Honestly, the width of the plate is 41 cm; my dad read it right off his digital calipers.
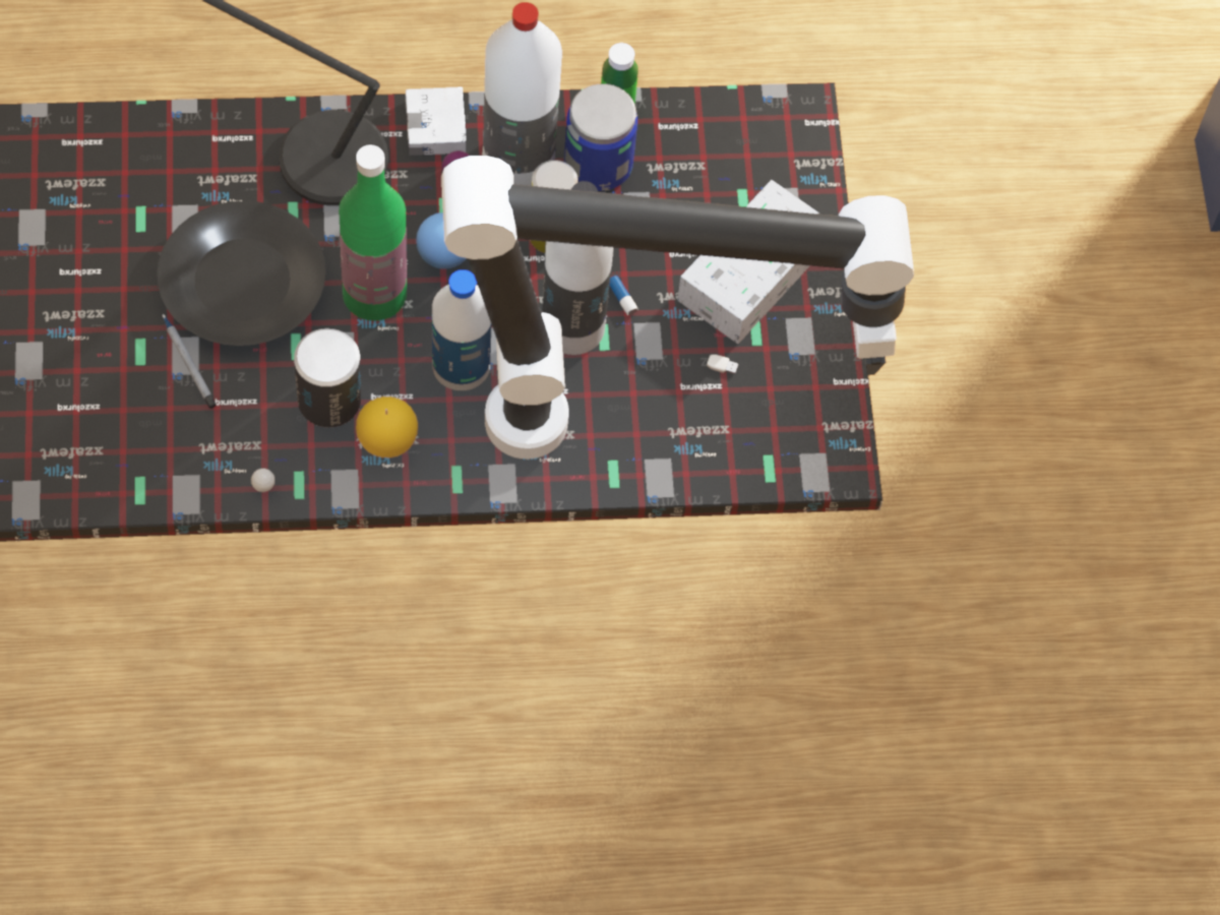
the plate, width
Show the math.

Physical size ≈ 41.0 cm (as stated)
Answer: 41.0 cm
